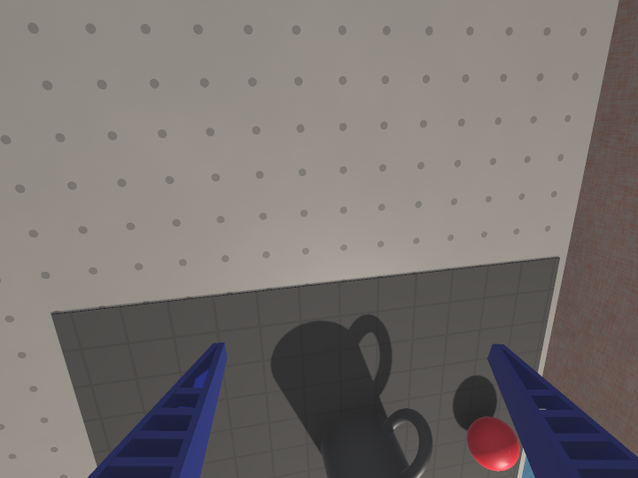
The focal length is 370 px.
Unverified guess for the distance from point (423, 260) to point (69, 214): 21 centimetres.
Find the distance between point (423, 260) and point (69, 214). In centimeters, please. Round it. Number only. 24
